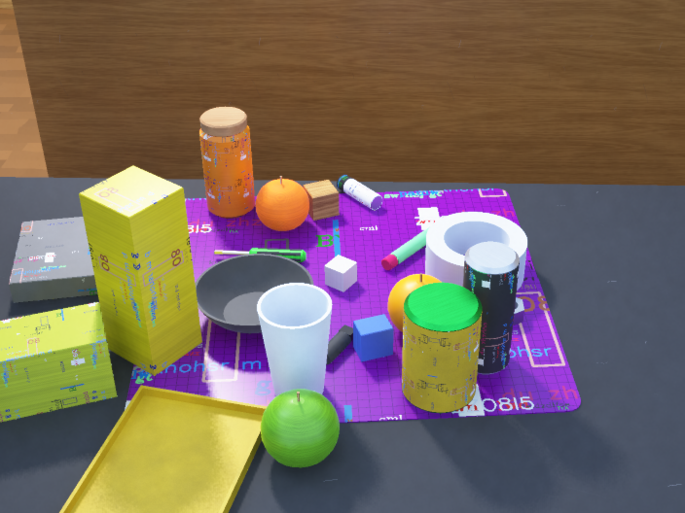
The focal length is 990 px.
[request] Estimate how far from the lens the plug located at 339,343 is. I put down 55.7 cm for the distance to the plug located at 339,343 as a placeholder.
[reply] approximately 103.1 cm
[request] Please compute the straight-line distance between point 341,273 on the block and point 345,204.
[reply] approximately 18.9 cm
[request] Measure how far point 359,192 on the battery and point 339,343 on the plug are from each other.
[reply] approximately 29.8 cm
